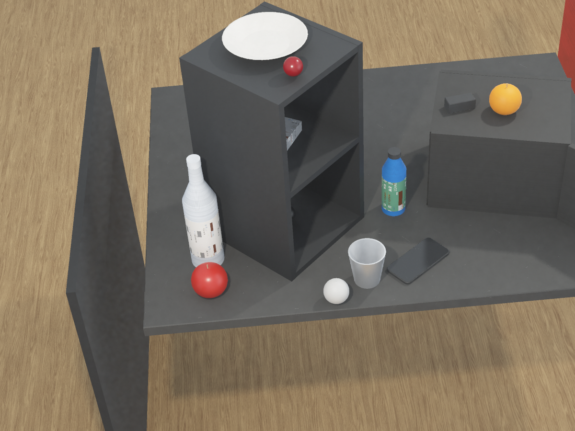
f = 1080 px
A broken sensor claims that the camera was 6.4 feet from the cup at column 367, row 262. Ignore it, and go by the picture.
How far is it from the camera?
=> That's 7.9 feet.
